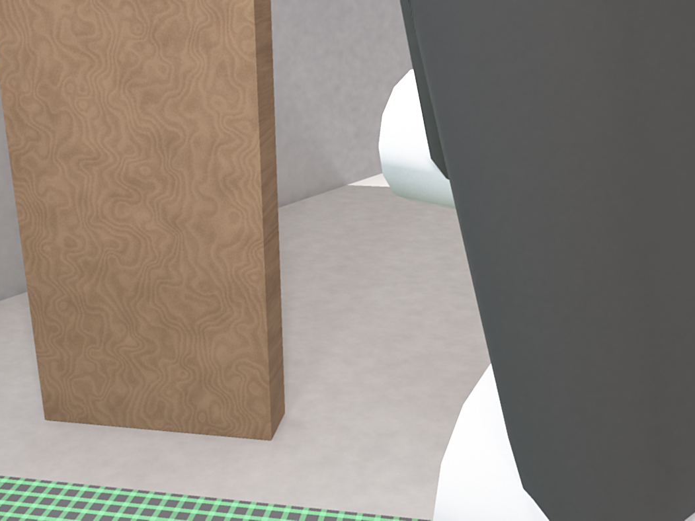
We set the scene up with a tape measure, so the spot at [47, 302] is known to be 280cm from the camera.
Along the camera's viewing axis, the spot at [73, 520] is 70.5cm out.
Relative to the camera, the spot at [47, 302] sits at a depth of 280cm.
